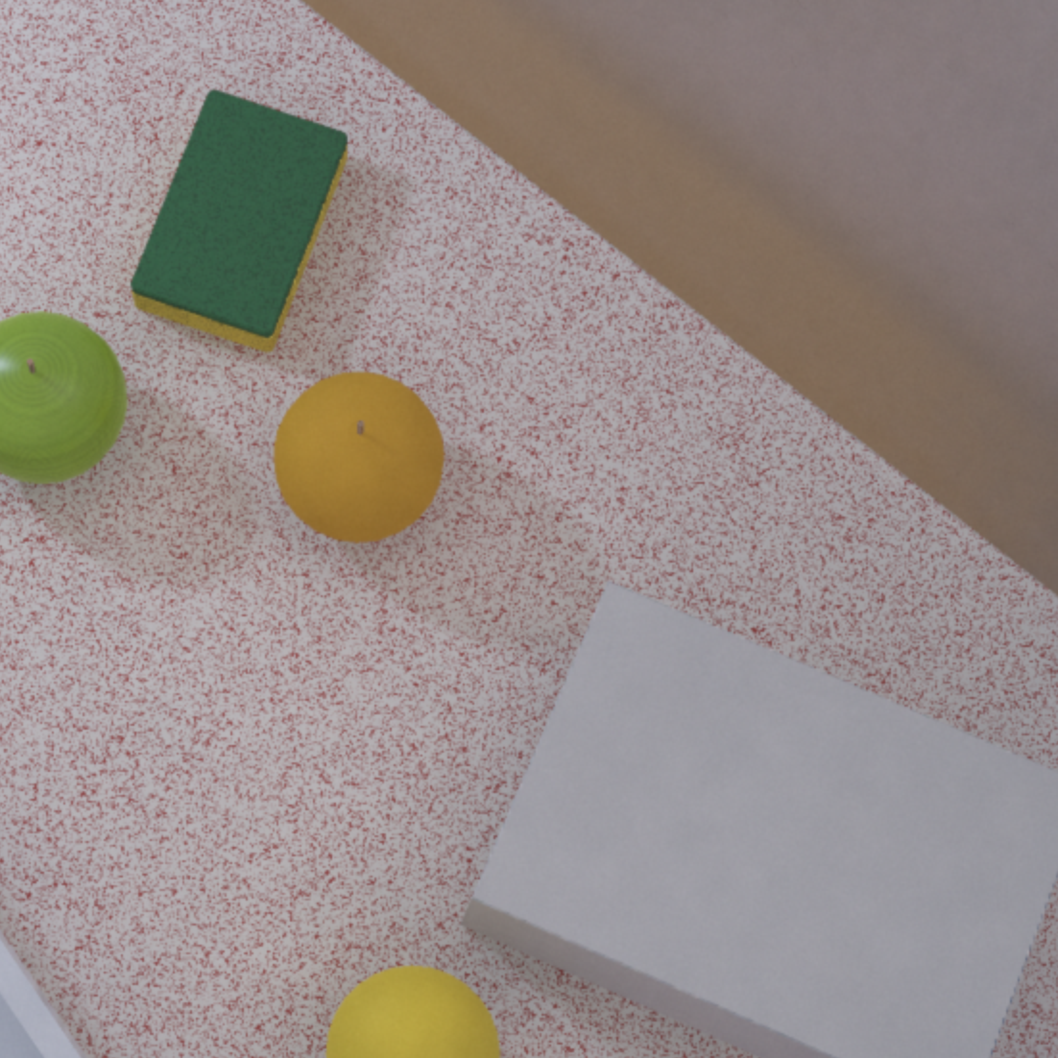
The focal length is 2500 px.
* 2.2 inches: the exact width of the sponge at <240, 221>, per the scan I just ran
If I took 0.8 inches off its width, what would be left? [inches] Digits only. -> 1.4
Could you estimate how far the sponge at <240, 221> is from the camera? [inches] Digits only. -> 35.4
